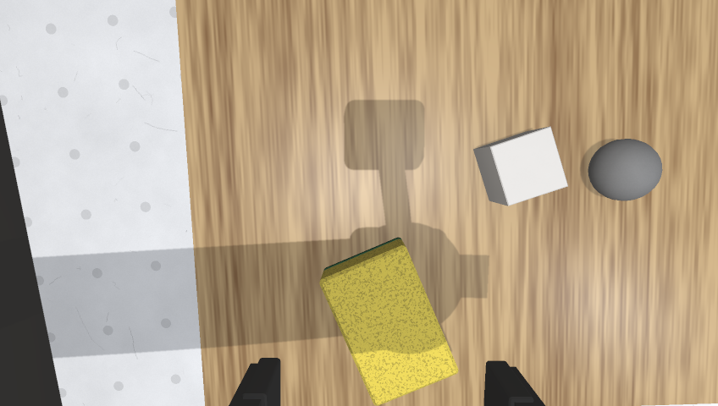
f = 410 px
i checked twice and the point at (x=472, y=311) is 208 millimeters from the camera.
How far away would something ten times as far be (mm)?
2080 millimeters

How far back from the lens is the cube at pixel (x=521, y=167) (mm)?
Approximately 174 millimeters

